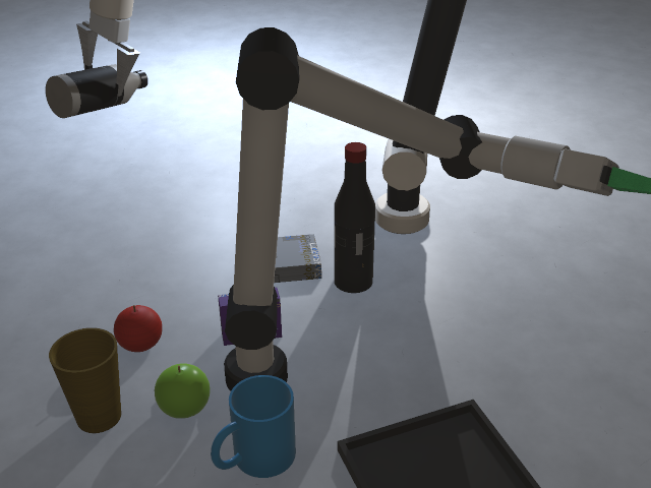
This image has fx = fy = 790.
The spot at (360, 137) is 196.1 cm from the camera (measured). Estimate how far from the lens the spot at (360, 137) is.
196.1 cm
